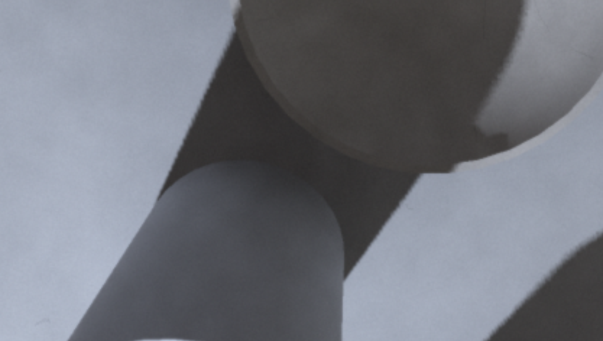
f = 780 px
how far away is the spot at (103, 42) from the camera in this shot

Roughly 0.265 m.

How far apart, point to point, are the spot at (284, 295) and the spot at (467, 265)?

Roughly 0.107 m.

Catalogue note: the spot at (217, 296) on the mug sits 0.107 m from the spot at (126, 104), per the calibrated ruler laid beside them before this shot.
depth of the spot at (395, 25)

0.252 m from the camera.

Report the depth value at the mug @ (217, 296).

It's 0.187 m away.

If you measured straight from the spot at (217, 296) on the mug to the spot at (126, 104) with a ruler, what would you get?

It comes to 0.107 m.

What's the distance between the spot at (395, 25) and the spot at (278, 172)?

I get 0.065 m.

